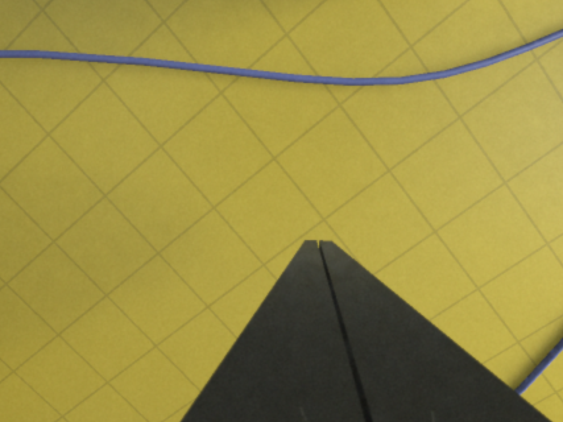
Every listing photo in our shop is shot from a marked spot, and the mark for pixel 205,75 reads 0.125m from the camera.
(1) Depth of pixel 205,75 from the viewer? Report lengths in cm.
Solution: 12.5 cm
